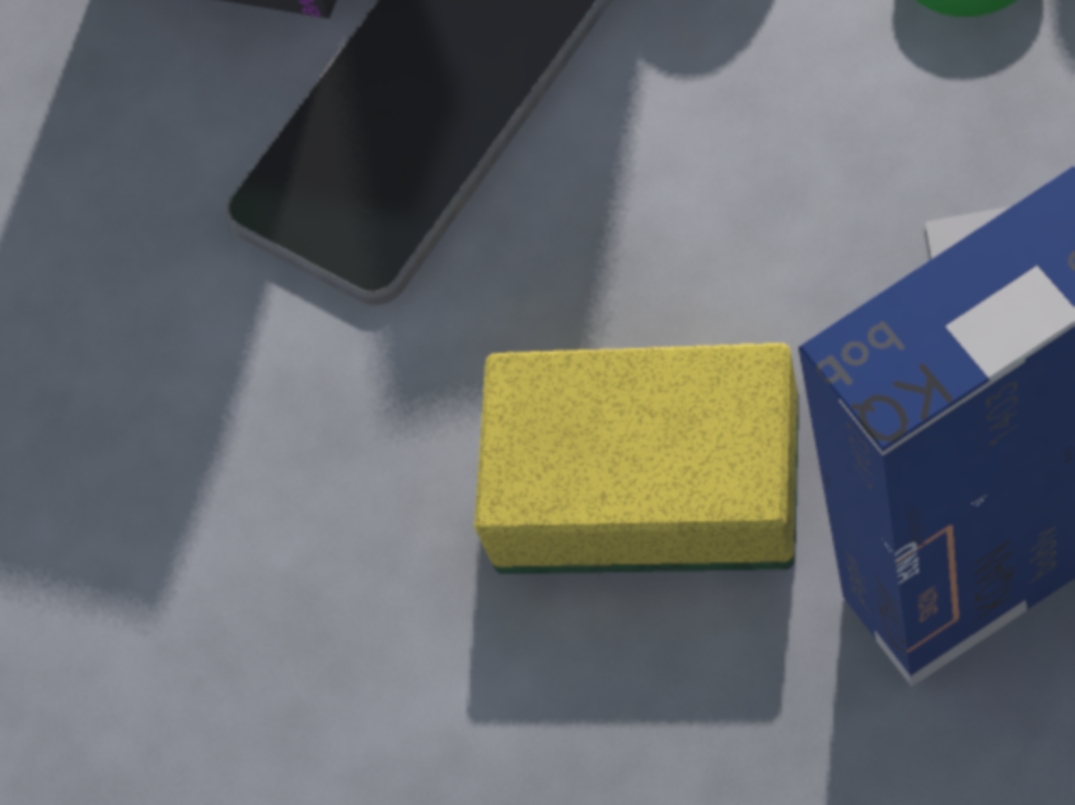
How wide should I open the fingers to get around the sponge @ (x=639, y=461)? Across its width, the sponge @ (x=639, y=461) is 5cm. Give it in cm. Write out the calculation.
Real span ≈ 5.0 cm (as stated)
So the width is 5.0 cm.
